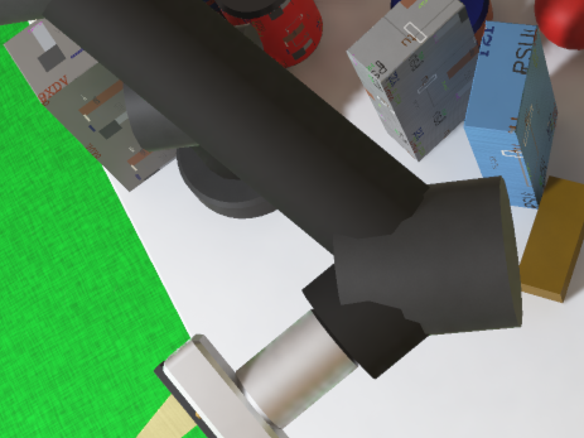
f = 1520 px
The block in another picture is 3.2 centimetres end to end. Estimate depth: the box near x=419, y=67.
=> 117.5 centimetres.
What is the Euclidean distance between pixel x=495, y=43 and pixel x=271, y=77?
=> 30.4 centimetres.
